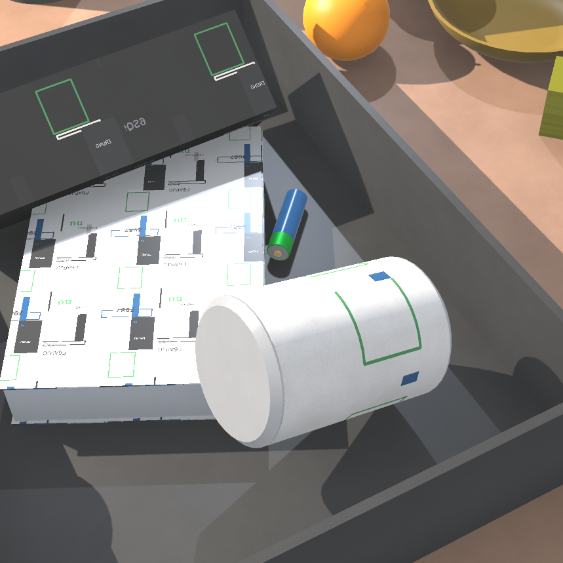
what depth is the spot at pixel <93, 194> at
about 649 mm

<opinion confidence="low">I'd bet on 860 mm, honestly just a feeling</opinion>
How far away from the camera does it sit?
about 649 mm

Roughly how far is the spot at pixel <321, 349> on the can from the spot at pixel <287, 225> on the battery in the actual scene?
about 180 mm

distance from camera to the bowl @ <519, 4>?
about 828 mm

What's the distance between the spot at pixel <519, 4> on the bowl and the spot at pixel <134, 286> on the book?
about 413 mm

